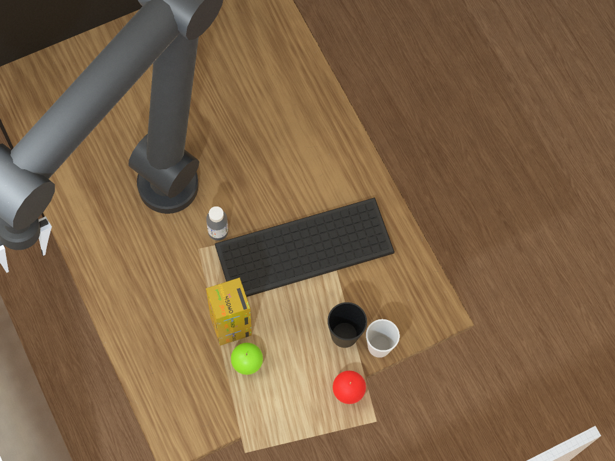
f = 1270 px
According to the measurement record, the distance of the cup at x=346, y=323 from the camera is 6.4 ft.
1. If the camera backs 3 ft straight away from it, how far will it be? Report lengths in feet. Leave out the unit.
9.4
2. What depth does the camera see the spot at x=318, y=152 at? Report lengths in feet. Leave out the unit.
6.7
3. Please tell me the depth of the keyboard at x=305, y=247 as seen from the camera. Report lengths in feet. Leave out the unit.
6.5
